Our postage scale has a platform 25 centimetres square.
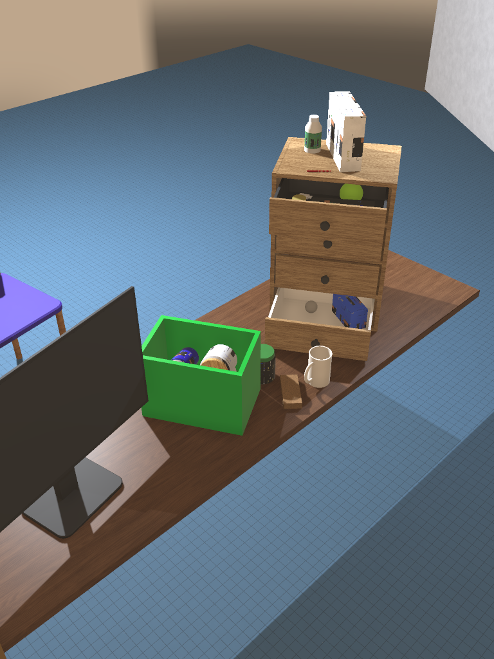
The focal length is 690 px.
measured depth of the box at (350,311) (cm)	223
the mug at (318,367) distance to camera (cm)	203
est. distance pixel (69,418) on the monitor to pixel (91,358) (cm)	15
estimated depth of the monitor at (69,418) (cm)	163
